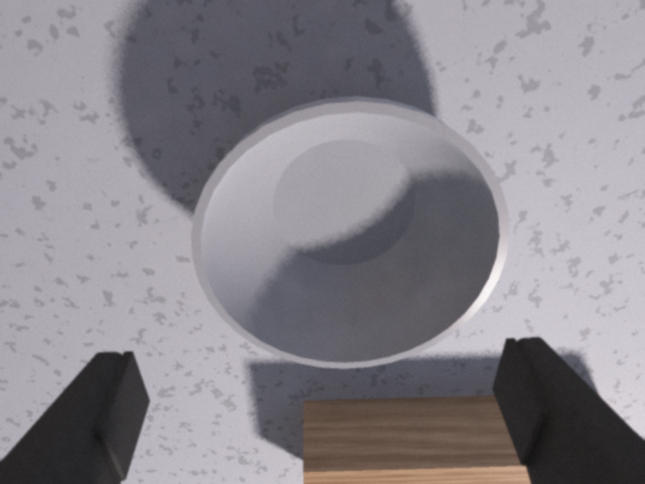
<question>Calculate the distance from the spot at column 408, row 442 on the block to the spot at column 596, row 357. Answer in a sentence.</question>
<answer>A string stretched from the spot at column 408, row 442 on the block to the spot at column 596, row 357 would measure 9.9 centimeters.</answer>
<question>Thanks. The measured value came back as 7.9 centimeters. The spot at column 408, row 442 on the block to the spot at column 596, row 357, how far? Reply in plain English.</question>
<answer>Straight-line distance, the spot at column 408, row 442 on the block to the spot at column 596, row 357: 7.9 centimeters.</answer>
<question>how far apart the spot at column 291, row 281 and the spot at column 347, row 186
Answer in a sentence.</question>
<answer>The direct distance between the spot at column 291, row 281 and the spot at column 347, row 186 works out to 3.5 centimeters.</answer>
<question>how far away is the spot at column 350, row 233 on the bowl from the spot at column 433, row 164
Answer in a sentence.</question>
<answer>The direct distance between the spot at column 350, row 233 on the bowl and the spot at column 433, row 164 works out to 3.4 centimeters.</answer>
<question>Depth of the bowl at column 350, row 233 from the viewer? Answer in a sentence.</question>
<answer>Relative to the camera, the bowl at column 350, row 233 sits at a depth of 15.2 centimeters.</answer>
